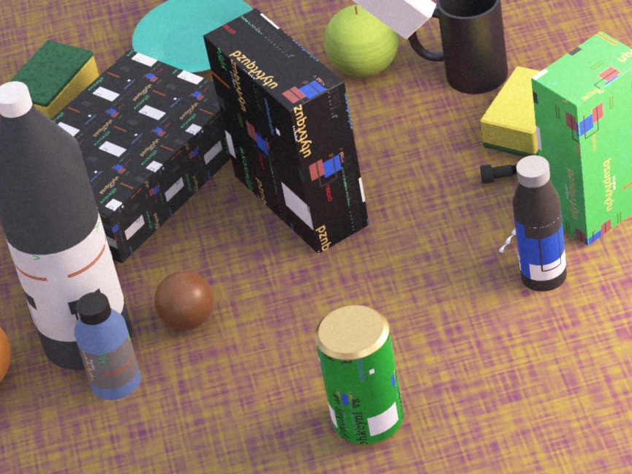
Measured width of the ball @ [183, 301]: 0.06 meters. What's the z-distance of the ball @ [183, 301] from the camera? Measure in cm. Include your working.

Physical span = 6.0 cm (as stated)
Endpoints: (154, 300), (213, 300)
Apparent span = 213 − 154 = 59 px
Focal length ≈ 2220 px
Depth = focal length × physical span / apparent span = 2220 × 6.0 / 59 = 225.8 cm
